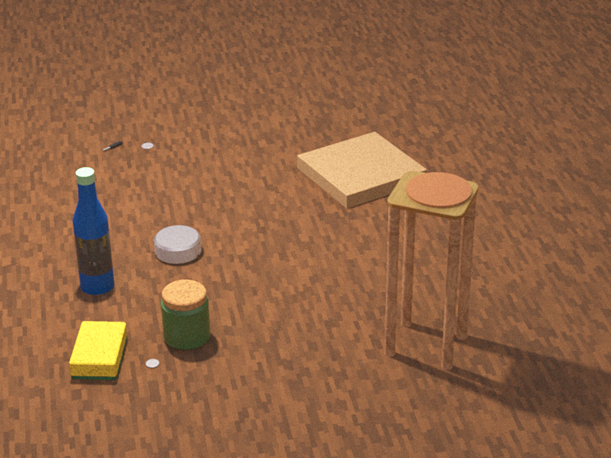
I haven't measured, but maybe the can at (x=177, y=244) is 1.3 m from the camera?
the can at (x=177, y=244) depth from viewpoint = 2.4 m
